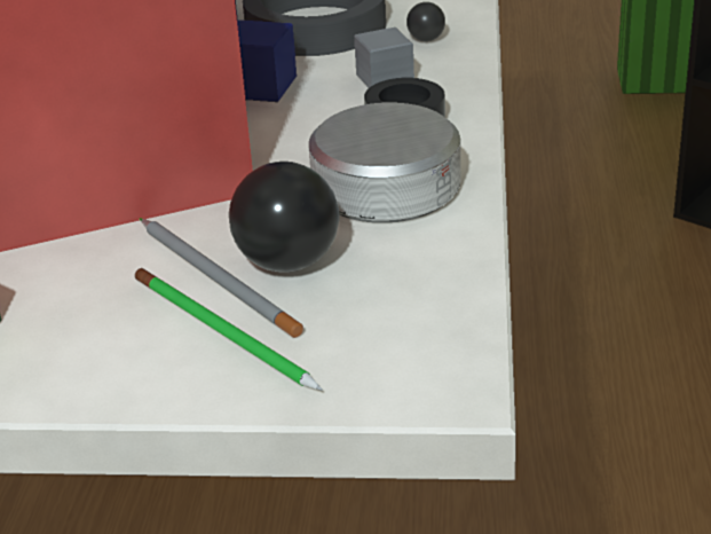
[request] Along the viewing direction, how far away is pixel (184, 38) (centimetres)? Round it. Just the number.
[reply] 68
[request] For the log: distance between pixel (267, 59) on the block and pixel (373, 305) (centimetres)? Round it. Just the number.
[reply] 24
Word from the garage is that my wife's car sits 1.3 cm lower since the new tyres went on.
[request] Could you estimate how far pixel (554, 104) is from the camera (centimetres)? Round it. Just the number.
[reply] 271
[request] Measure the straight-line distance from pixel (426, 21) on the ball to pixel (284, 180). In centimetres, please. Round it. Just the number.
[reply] 29
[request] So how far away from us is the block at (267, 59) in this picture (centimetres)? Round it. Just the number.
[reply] 83
